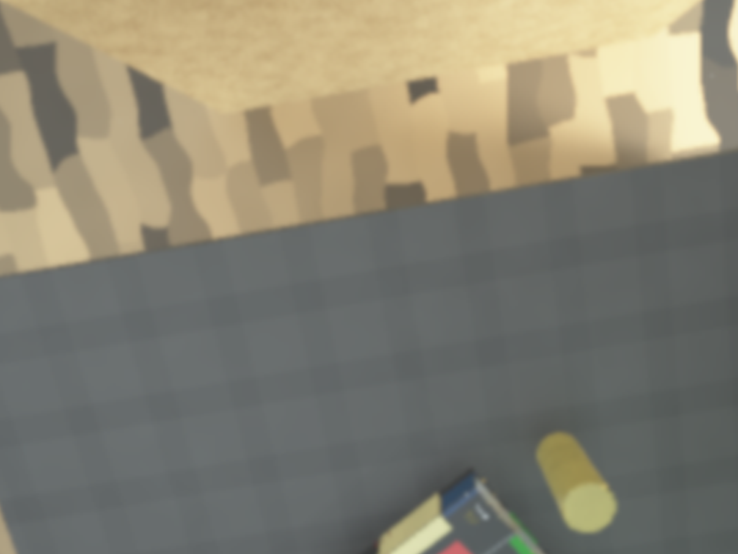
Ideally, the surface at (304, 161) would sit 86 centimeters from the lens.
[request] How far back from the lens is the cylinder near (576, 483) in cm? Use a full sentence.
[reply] Relative to the camera, the cylinder near (576, 483) sits at a depth of 31.5 centimeters.
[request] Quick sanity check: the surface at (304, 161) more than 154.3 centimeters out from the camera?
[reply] no
